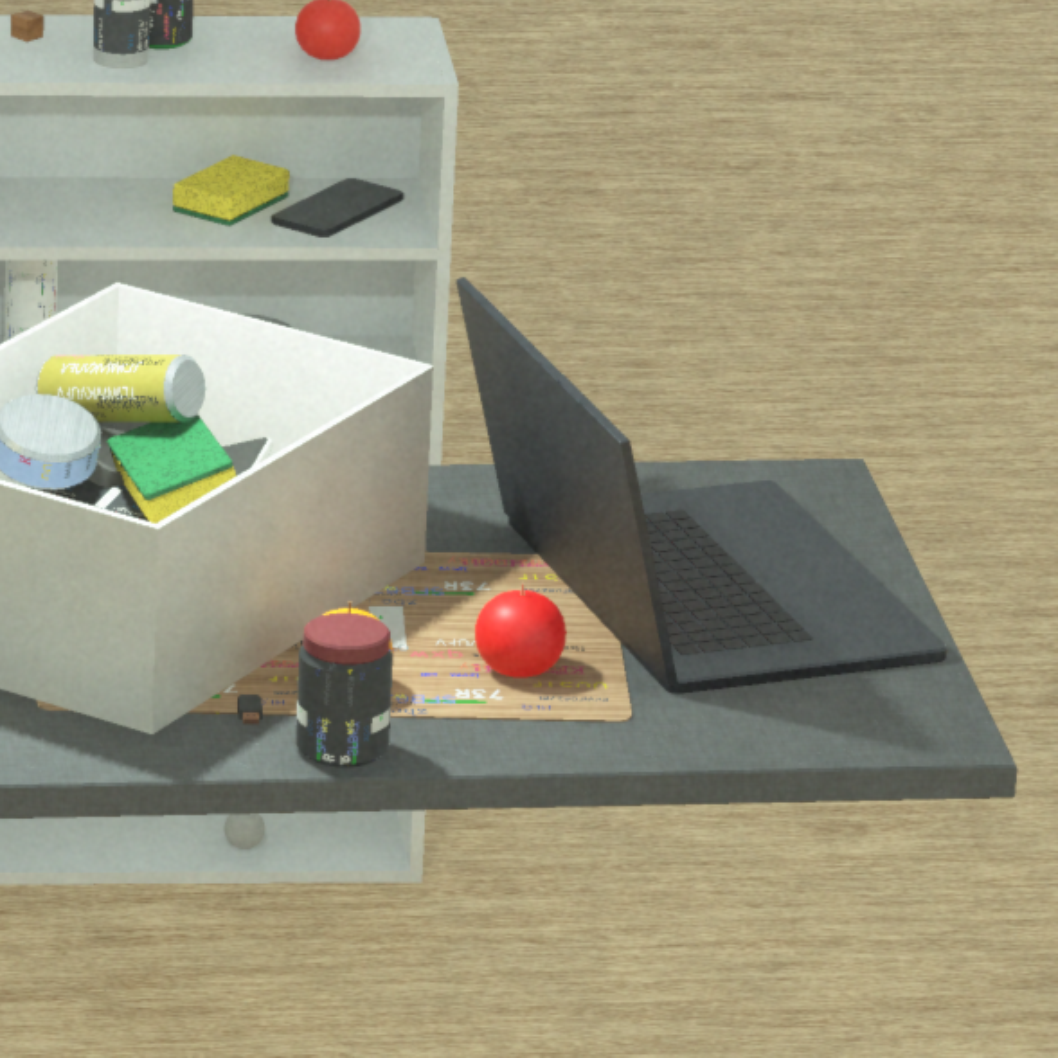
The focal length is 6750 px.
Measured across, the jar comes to 0.07 m.
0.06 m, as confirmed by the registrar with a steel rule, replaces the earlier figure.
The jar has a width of 0.06 m.
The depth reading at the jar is 4.4 m.
